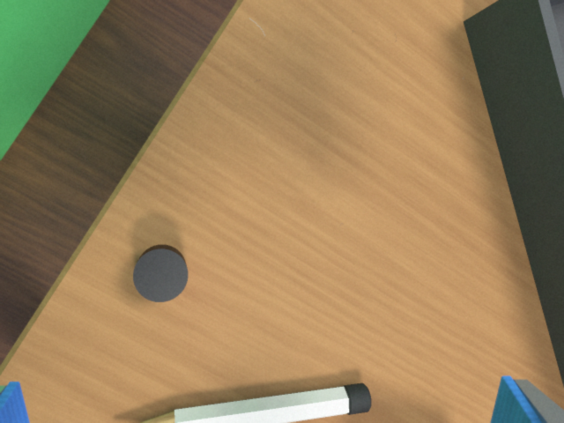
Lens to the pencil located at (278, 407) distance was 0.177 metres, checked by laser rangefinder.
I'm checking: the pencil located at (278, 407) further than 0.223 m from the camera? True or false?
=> False.
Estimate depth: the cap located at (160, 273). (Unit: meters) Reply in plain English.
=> 0.159 m from the camera.
